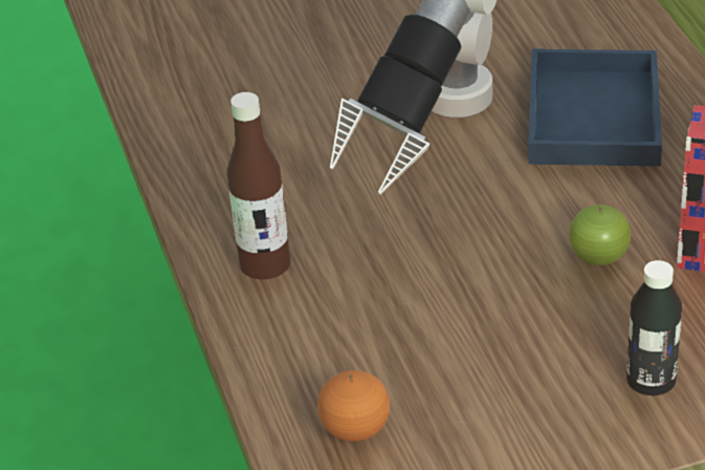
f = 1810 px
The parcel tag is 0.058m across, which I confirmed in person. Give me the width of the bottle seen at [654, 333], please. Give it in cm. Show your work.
Distance from the camera ≈ 192.2 cm
Endpoints: (630, 327), (679, 329)
Span in the image = √((679 − 630)² + (329 − 327)²) = 49 px
True span = distance from the camera × span in the image ÷ focal length = 192.2 × 49 ÷ 1810 = 5.2 cm
